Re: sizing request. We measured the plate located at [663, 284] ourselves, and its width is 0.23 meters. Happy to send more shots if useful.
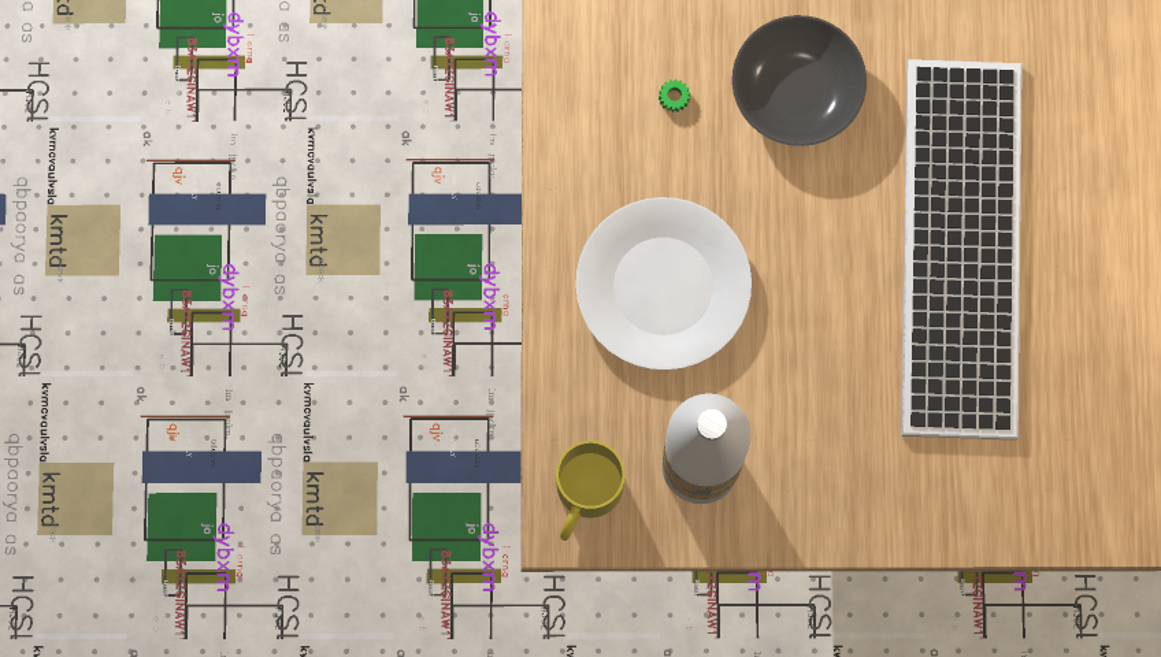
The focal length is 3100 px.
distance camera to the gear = 4.16 meters.
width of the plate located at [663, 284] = 0.23 meters.
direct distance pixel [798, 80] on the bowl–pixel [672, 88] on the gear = 0.17 meters.
